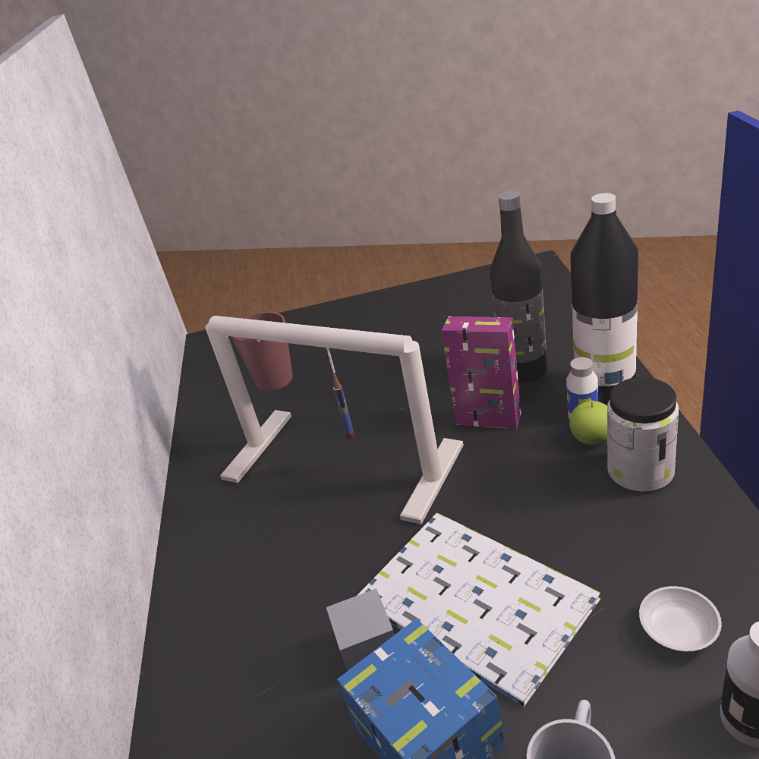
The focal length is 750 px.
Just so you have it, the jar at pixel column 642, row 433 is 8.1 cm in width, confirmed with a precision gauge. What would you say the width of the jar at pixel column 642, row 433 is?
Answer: 8.1 cm wide.
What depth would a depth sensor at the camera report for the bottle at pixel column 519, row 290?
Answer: 110.6 cm.
